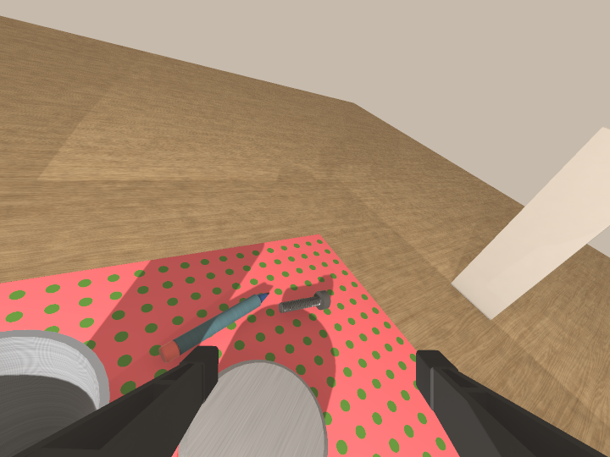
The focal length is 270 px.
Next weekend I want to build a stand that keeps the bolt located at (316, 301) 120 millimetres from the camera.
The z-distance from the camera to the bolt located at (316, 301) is 268 millimetres.
